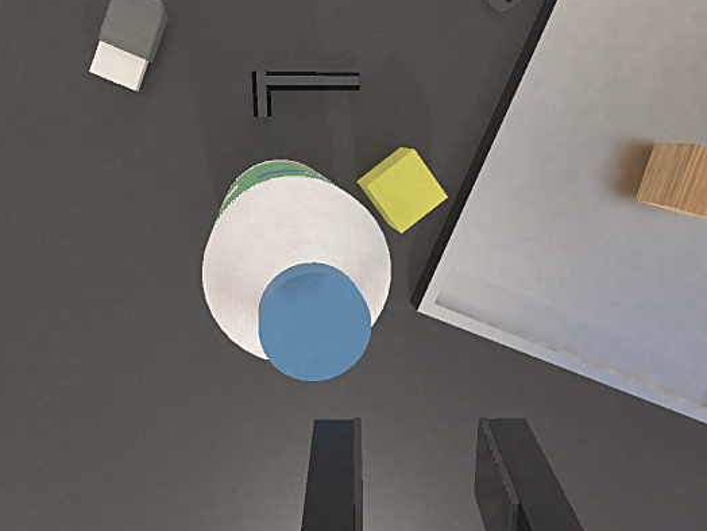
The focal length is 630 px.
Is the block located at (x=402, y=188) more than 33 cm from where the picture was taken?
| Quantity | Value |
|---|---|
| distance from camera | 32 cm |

No

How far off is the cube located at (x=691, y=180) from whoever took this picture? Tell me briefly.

Depth: 34 cm.

